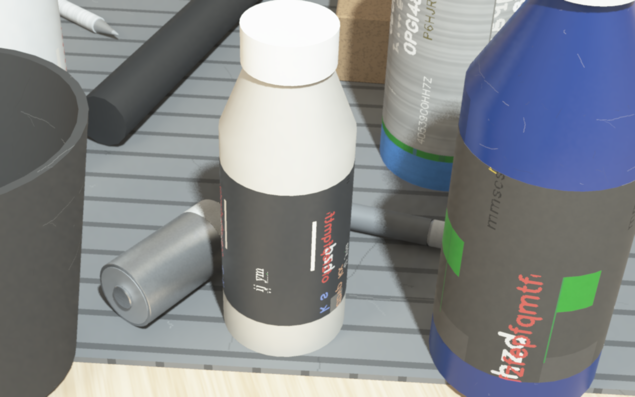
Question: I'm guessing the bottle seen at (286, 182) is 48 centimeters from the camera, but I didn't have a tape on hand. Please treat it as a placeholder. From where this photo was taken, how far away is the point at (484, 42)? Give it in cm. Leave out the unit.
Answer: 40.6

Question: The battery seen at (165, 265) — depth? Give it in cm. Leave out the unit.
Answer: 37

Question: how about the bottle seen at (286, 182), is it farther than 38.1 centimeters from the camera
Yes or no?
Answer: no

